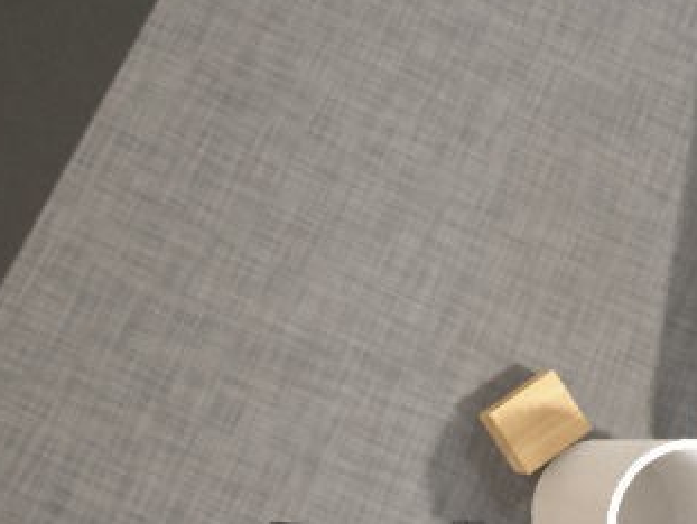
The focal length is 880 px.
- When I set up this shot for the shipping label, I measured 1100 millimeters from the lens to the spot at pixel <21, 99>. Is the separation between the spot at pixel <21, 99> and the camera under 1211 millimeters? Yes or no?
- yes
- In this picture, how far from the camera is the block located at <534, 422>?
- Depth: 354 millimeters.
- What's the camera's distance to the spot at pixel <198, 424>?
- The depth is 362 millimeters.
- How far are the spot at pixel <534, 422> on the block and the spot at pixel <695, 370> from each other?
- It comes to 86 millimeters.
